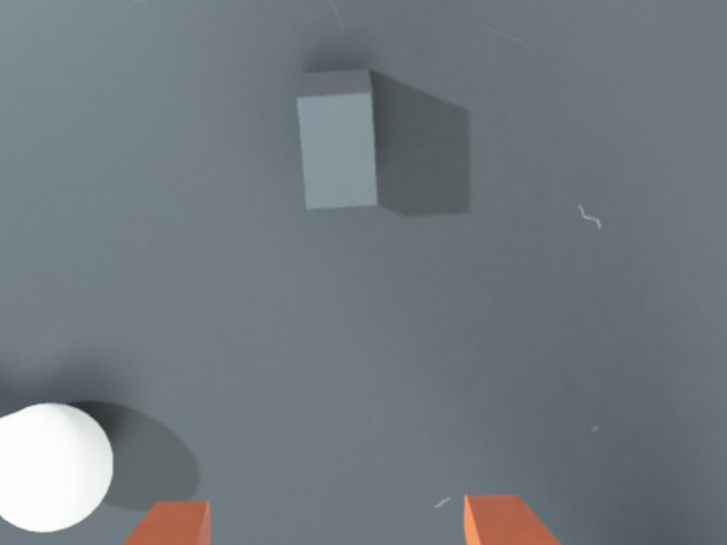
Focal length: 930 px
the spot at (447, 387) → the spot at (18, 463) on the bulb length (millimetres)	183
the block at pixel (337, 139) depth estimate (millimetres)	325
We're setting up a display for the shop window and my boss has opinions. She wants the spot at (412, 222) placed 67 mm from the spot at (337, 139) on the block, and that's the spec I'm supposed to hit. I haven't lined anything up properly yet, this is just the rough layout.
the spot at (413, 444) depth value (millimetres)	426
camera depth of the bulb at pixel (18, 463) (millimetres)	368
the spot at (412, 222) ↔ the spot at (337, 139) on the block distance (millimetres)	69
